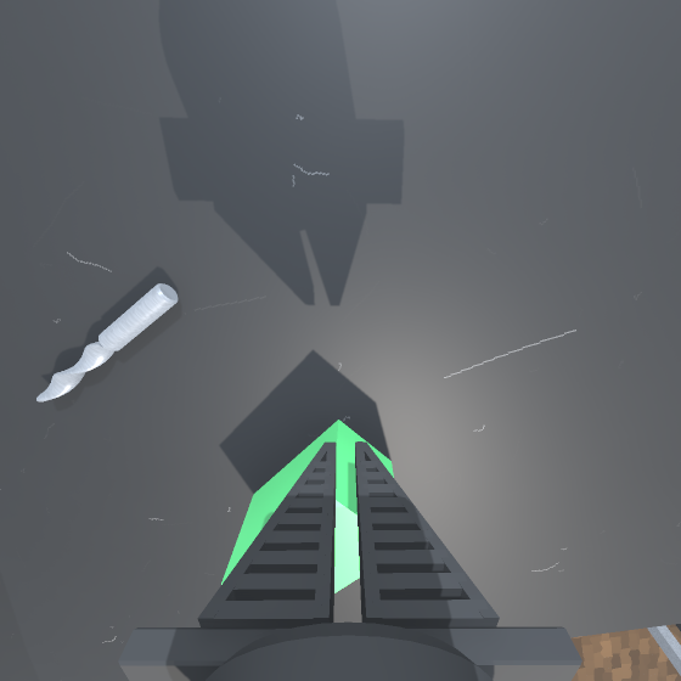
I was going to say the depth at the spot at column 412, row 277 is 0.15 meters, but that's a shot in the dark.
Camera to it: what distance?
0.16 meters

